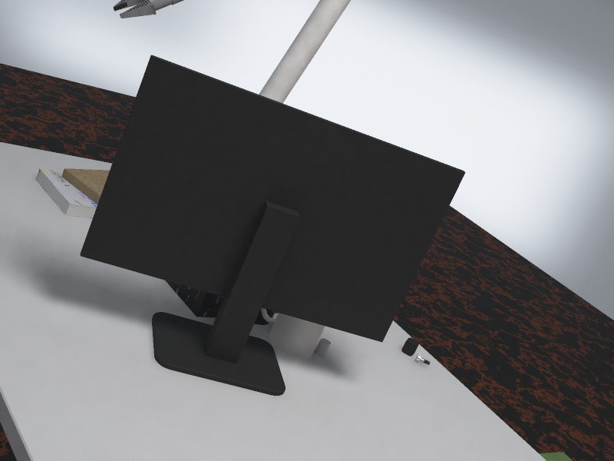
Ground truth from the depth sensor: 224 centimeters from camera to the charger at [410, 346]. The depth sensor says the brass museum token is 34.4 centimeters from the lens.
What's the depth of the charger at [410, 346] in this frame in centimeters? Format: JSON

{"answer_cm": 224}

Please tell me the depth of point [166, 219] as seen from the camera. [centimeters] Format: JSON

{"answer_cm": 168.4}

